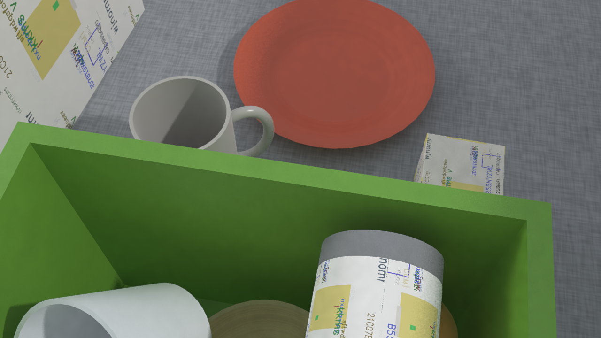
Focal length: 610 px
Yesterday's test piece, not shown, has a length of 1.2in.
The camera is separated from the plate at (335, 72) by 25.7in.
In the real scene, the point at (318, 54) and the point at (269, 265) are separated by 12.1in, point to point.
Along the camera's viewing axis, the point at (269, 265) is 17in out.
